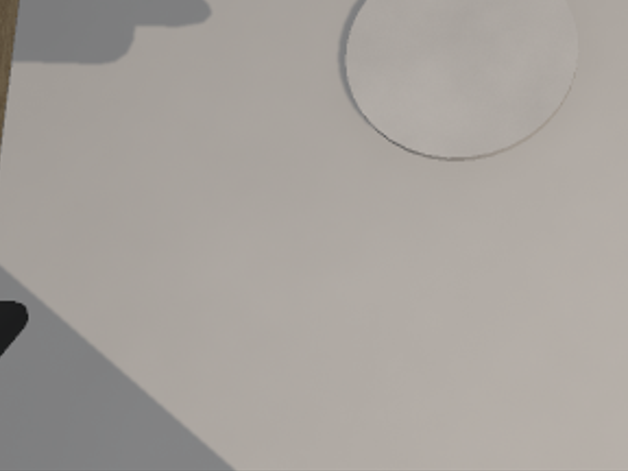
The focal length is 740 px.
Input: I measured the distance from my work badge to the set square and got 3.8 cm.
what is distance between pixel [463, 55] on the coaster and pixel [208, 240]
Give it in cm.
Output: 12.2
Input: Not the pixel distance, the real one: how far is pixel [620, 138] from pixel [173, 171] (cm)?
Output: 17.6
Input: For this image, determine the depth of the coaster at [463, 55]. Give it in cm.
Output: 28.3
